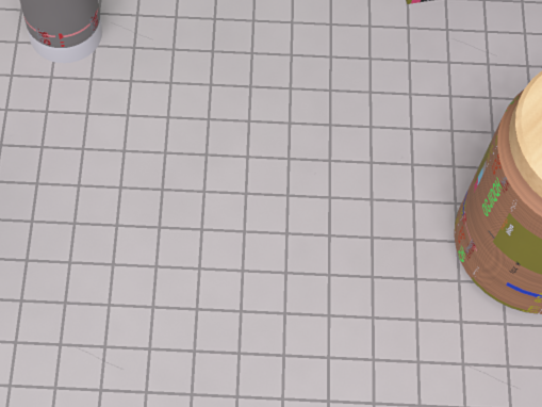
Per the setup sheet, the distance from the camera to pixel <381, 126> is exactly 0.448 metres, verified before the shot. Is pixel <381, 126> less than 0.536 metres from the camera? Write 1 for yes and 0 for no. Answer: 1
